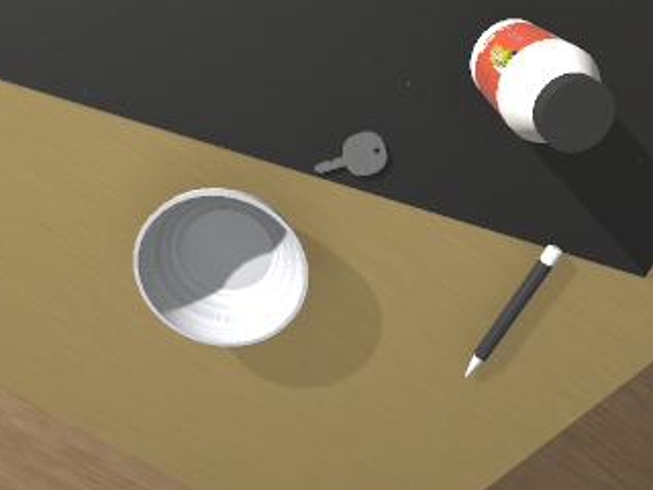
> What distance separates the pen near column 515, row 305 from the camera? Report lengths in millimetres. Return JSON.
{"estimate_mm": 438}
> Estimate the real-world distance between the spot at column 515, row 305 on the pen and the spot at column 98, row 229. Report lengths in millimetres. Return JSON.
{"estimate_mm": 292}
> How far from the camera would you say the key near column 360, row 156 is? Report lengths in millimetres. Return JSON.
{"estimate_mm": 403}
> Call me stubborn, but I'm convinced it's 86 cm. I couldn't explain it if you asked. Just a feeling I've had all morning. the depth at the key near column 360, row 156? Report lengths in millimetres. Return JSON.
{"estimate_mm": 403}
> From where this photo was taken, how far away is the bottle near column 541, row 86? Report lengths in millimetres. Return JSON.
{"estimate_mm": 278}
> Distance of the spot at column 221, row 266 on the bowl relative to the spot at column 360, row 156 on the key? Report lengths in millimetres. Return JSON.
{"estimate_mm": 123}
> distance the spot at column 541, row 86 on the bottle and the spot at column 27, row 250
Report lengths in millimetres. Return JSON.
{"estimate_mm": 350}
